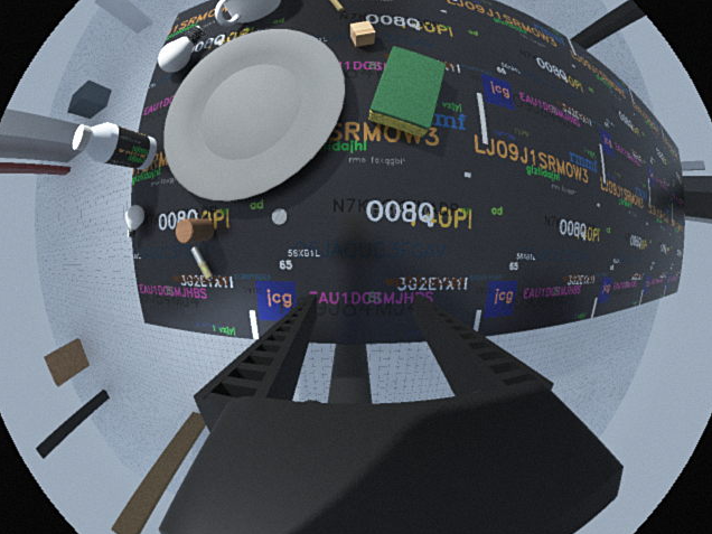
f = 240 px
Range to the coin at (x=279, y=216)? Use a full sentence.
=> The coin at (x=279, y=216) has a depth from the camera of 25.6 centimetres.
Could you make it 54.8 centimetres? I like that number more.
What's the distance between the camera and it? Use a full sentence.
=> The camera sees the coin at (x=279, y=216) at a depth of 25.6 centimetres.
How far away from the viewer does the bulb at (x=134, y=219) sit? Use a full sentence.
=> The bulb at (x=134, y=219) sits 22.8 centimetres from the camera.
